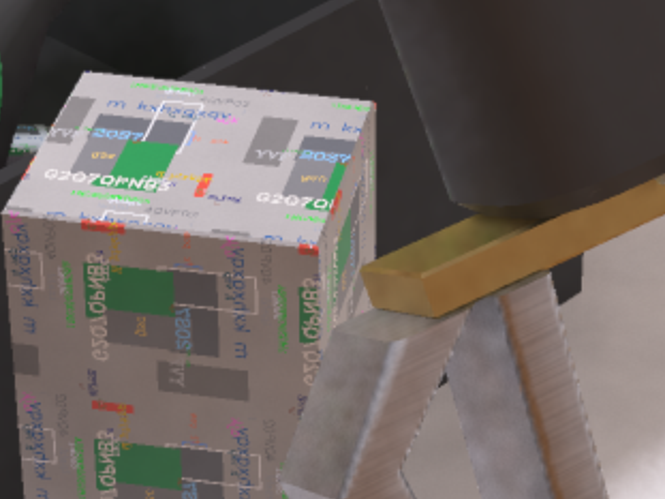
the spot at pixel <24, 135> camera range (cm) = 97.4
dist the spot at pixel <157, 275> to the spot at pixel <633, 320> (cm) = 36.9
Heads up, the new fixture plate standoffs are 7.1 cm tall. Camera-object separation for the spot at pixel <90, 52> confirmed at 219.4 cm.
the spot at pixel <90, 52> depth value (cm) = 219.4
